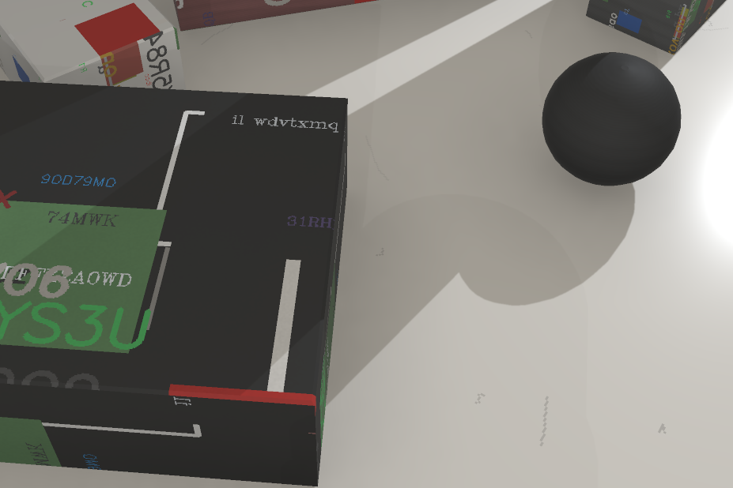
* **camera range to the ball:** 287 millimetres
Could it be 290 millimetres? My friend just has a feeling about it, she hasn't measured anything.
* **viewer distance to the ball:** 287 millimetres
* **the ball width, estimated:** 41 millimetres
